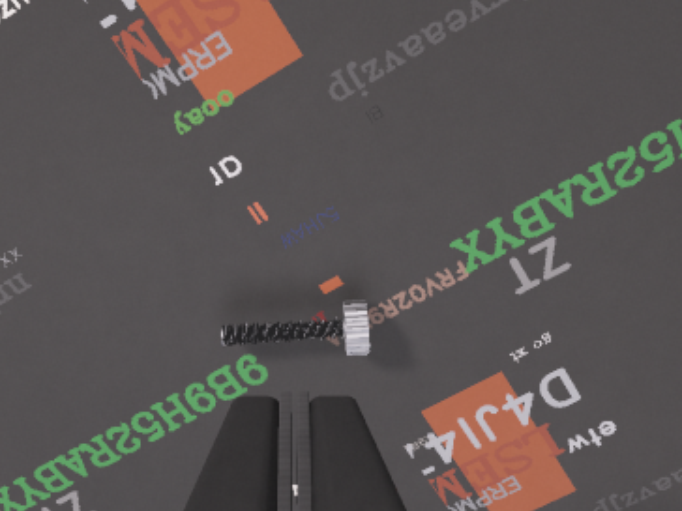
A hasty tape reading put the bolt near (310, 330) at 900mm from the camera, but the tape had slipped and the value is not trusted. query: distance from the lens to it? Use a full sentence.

Along the camera's viewing axis, the bolt near (310, 330) is 243mm out.

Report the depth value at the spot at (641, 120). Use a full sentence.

The range from the camera to the spot at (641, 120) is 233mm.

